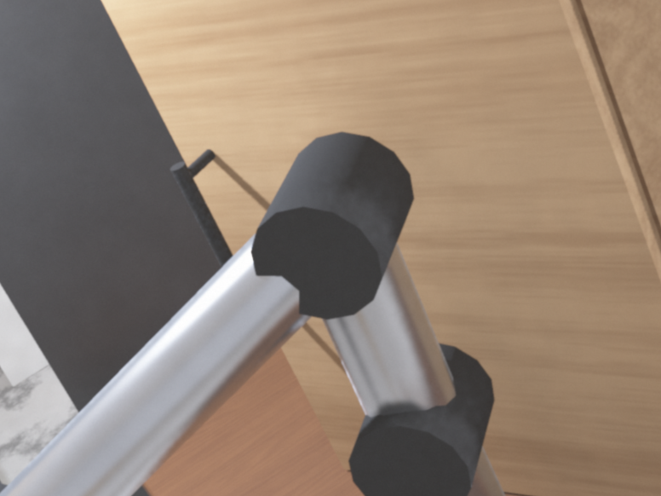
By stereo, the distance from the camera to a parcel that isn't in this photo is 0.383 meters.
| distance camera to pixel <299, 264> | 0.774 meters |
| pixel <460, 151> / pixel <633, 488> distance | 0.266 meters |
